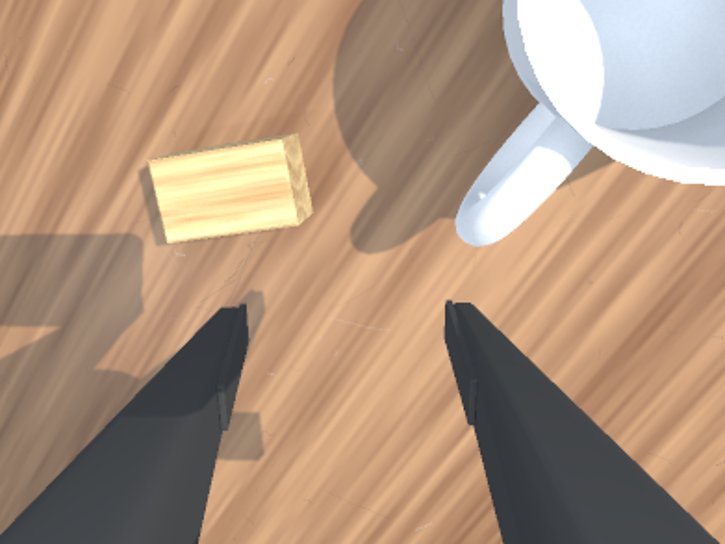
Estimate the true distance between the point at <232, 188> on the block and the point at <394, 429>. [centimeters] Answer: 10.1
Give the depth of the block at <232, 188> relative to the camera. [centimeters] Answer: 20.8
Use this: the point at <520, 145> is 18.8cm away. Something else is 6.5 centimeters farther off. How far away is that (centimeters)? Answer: 25.3
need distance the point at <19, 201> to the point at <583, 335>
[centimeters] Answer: 19.6
